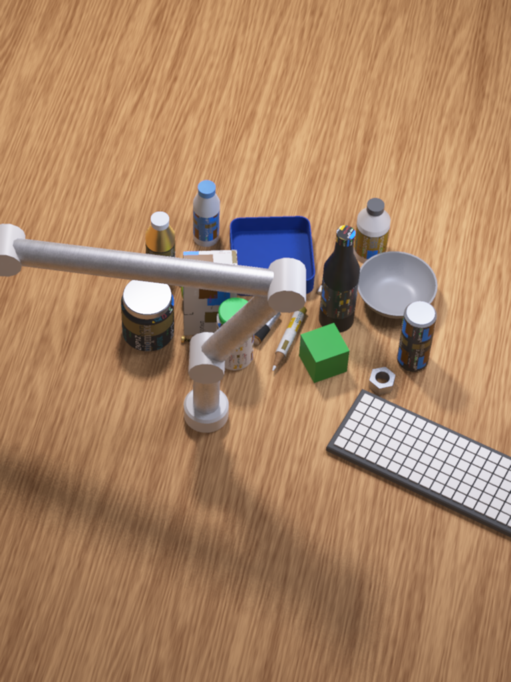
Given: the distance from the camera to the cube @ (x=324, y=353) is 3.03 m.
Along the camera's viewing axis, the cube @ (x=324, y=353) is 3.03 m out.
